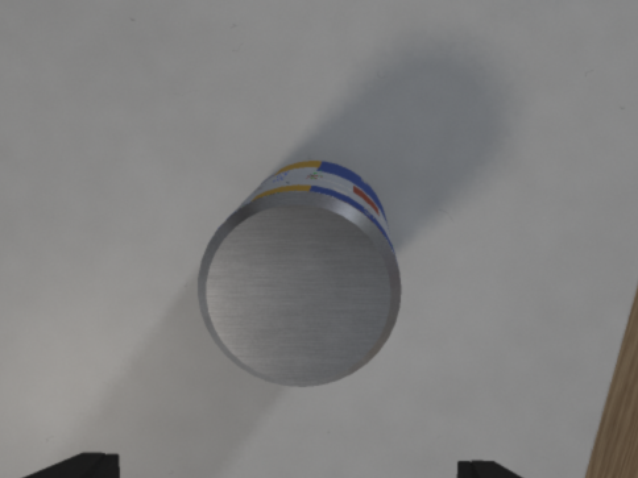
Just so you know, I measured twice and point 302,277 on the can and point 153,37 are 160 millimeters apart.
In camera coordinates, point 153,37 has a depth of 320 millimeters.
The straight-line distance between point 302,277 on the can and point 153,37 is 160 millimeters.
